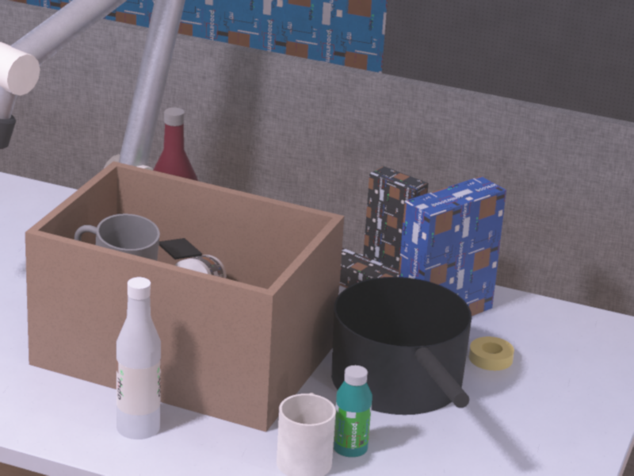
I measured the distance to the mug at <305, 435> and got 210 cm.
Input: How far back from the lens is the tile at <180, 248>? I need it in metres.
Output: Relative to the camera, the tile at <180, 248> sits at a depth of 2.35 m.
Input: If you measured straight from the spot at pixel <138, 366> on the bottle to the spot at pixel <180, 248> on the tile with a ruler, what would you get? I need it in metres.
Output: The 3D distance between the spot at pixel <138, 366> on the bottle and the spot at pixel <180, 248> on the tile comes to 0.26 m.
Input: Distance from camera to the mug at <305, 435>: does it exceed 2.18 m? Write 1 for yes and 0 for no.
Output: 0
